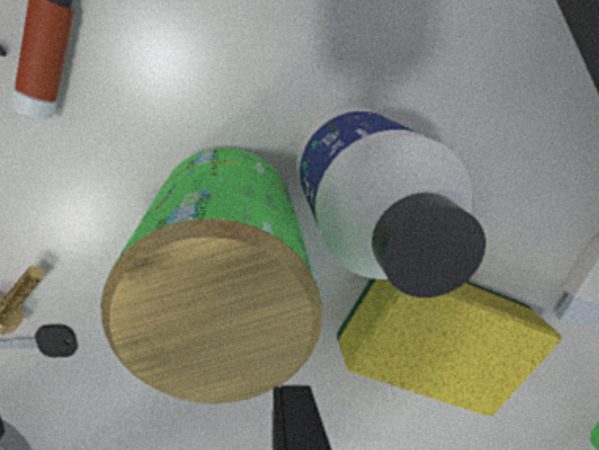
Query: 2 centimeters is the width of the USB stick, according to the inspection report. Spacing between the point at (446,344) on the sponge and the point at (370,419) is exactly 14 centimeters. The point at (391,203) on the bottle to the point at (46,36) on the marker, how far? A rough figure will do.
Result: 21 centimeters
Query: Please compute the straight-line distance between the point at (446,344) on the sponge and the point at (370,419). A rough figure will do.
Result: 14 centimeters
